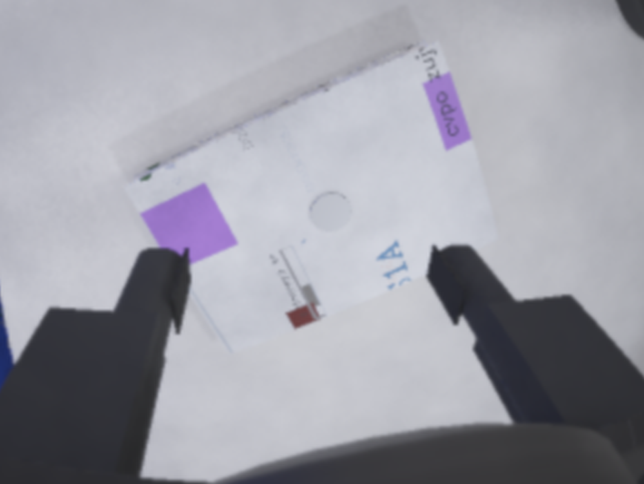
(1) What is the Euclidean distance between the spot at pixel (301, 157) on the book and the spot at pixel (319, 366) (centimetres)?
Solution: 15.5 cm
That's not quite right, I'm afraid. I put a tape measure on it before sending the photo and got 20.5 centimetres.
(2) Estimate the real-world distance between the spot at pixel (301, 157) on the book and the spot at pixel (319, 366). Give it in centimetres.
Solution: 20.5 cm
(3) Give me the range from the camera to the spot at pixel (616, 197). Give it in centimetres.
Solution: 37.7 cm
